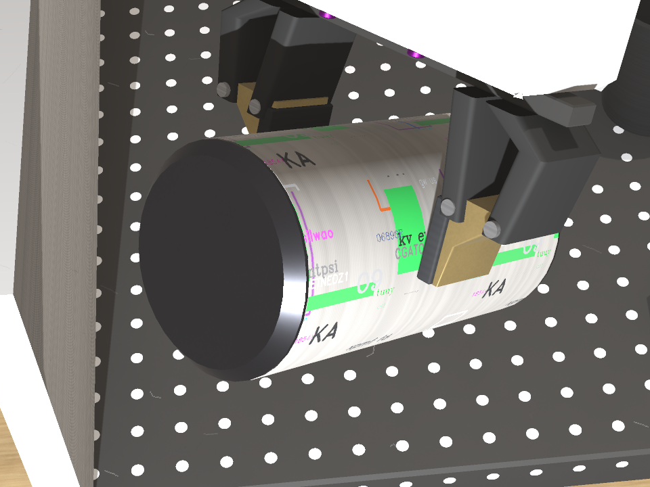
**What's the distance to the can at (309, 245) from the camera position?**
approximately 34.8 cm

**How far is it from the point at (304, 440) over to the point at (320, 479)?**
approximately 2.2 cm

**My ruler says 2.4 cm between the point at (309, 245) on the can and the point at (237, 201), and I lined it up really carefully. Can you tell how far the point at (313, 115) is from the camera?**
approximately 44 cm

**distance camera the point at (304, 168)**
approximately 37.3 cm

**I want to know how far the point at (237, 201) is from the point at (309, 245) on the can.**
2.4 cm

